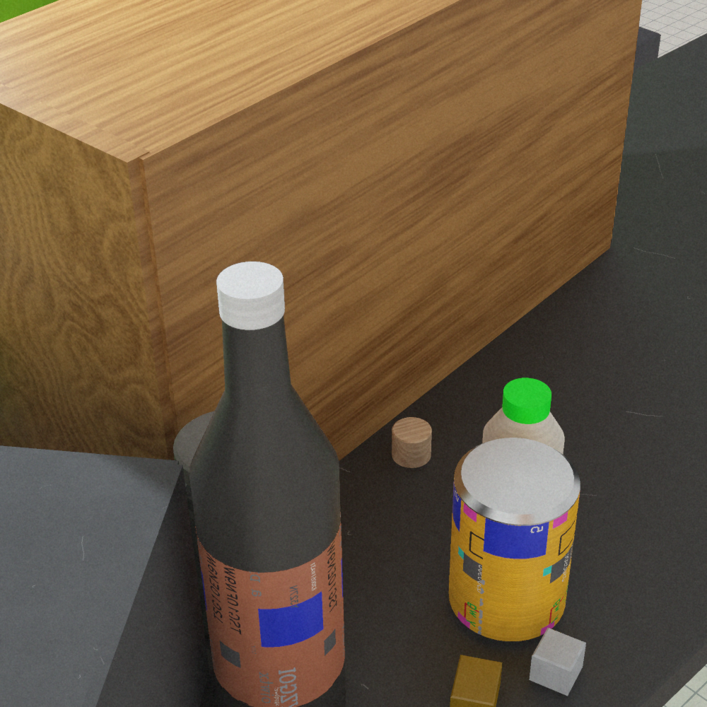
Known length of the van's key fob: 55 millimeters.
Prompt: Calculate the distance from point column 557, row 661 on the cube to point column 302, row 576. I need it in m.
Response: 0.189m

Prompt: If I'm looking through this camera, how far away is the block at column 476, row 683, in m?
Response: 0.741m

